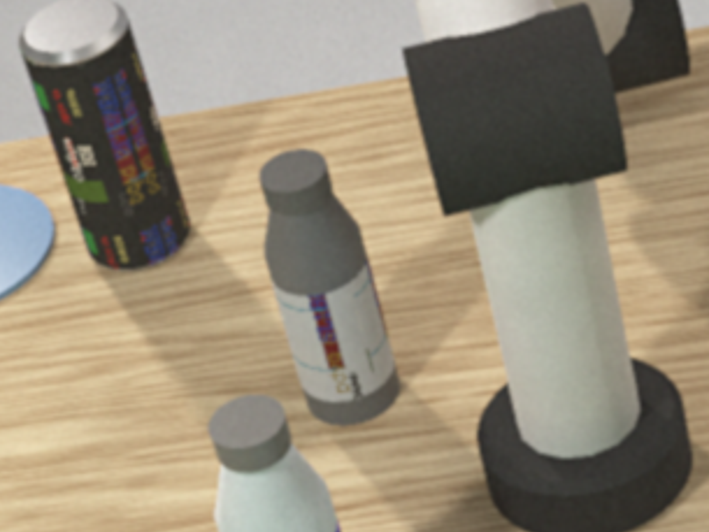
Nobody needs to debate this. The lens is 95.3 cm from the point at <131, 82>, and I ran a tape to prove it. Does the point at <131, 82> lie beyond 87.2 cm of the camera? Yes.
